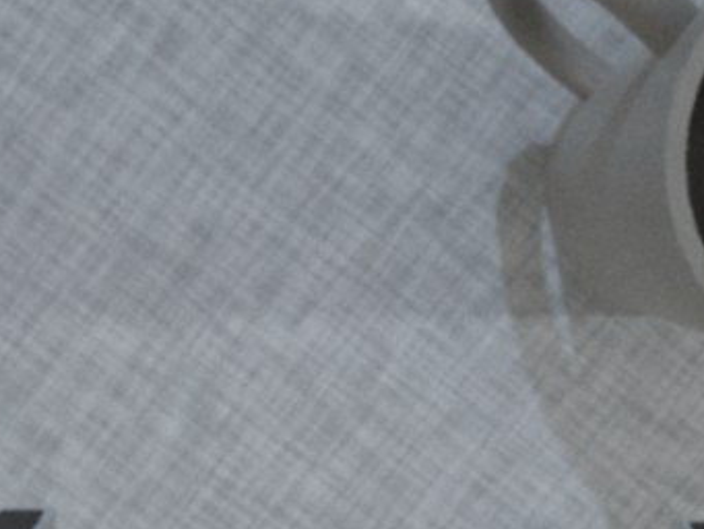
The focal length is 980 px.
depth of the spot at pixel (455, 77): 247 mm.
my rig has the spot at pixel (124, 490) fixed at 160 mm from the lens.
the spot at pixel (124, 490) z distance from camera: 160 mm.
